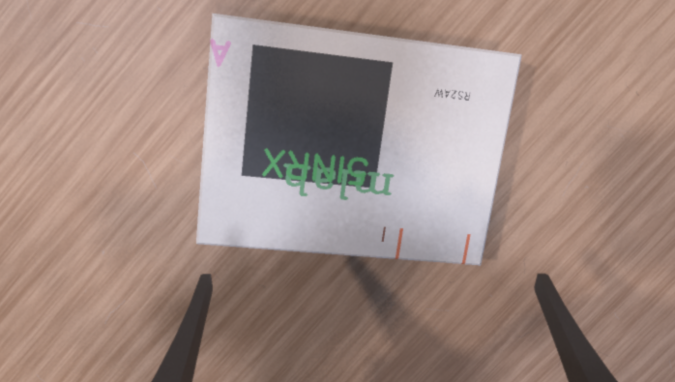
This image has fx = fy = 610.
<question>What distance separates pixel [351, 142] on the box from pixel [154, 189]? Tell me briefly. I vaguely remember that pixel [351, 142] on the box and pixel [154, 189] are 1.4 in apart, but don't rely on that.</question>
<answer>Approximately 2.8 in.</answer>
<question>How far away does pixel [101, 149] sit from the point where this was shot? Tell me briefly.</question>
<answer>It's 7.9 in away.</answer>
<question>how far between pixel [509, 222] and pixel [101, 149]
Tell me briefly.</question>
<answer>~5.8 in</answer>
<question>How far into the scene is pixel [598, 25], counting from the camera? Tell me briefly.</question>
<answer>Close to 8.3 in.</answer>
